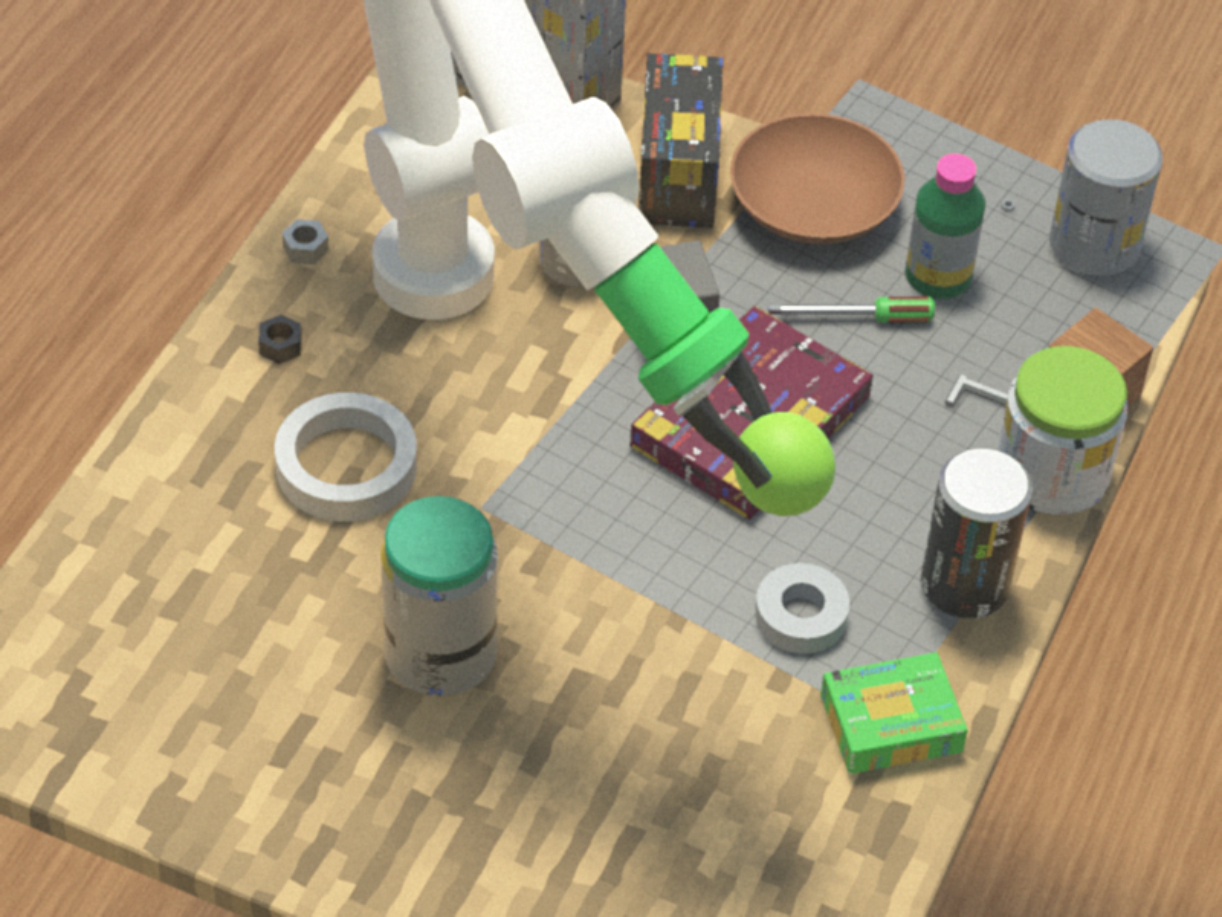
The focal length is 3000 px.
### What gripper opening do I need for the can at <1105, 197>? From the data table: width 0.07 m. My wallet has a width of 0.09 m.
0.07 m.

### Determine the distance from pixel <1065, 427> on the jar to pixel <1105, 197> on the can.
0.24 m.

